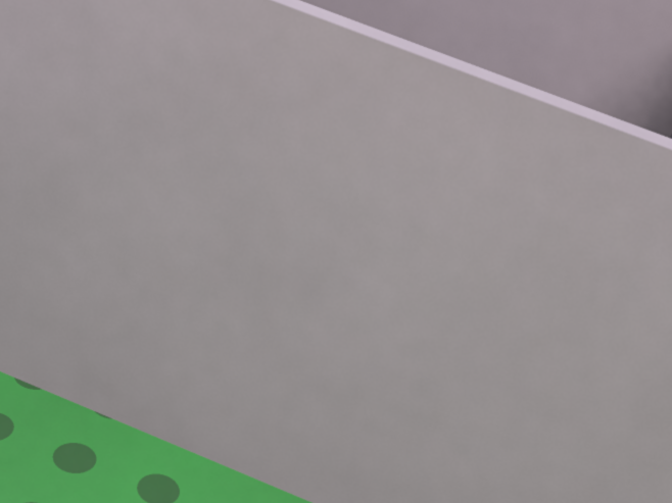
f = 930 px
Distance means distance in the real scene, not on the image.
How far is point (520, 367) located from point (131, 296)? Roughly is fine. roughly 13 cm
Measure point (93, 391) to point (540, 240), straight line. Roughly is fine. roughly 17 cm
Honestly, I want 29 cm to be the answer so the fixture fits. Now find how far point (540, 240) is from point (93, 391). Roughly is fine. roughly 17 cm
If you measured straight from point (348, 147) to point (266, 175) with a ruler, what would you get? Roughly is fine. roughly 3 cm
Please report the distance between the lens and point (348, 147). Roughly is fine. roughly 28 cm
